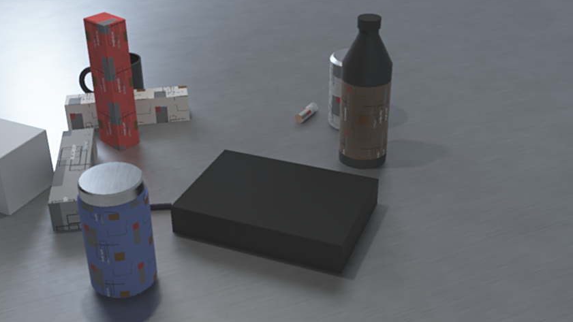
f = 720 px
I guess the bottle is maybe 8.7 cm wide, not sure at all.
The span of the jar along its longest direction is 14.2 cm.
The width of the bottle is 6.4 cm.
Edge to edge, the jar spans 6.9 cm.
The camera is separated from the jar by 71.2 cm.
